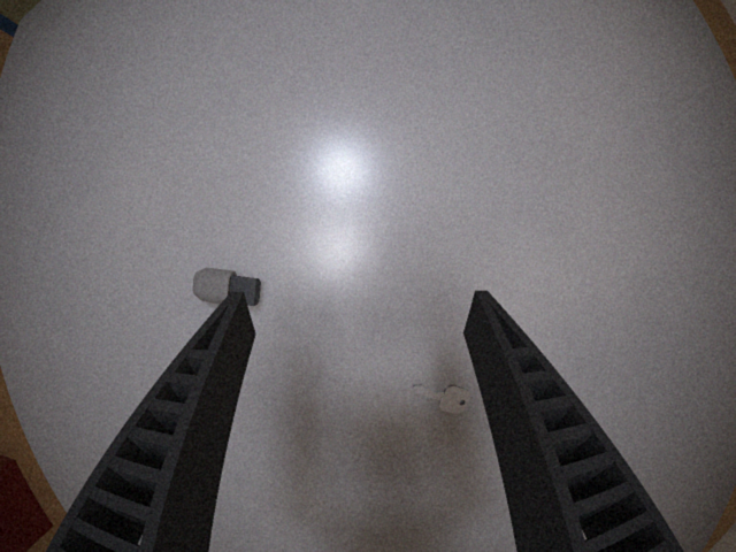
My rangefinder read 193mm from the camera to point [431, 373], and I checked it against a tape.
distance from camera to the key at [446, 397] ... 191mm
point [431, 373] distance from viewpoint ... 193mm
